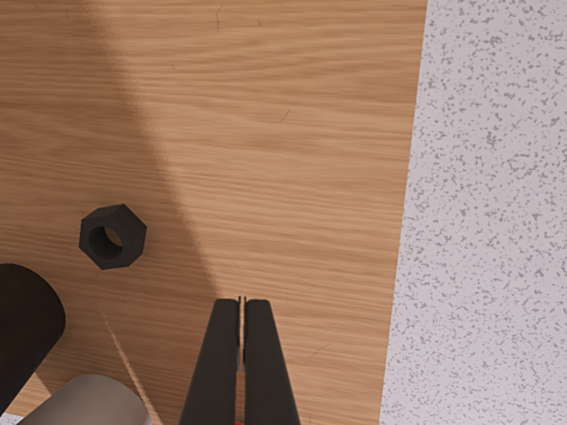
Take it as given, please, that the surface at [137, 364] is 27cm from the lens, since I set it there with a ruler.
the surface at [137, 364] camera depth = 27cm
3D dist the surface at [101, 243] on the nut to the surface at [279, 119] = 10.5cm
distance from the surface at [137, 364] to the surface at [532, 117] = 21.9cm
